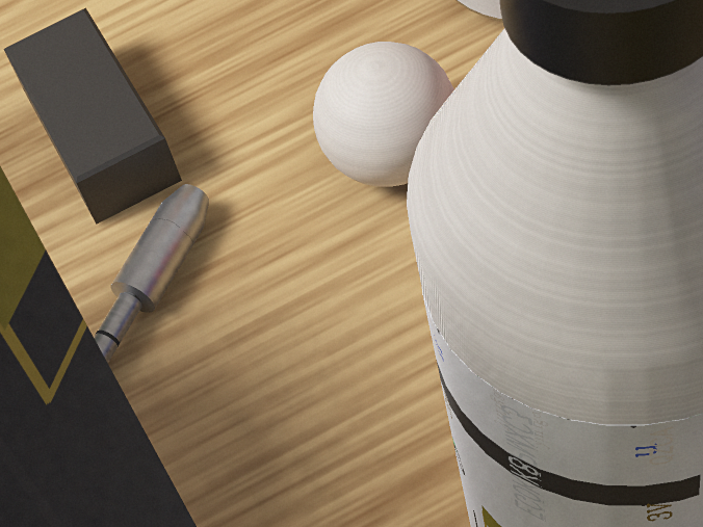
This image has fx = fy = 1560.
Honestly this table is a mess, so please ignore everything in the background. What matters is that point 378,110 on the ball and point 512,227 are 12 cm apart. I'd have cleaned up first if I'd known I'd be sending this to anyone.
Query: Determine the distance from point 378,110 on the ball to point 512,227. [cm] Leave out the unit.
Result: 12
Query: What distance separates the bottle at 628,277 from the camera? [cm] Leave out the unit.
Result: 16.5
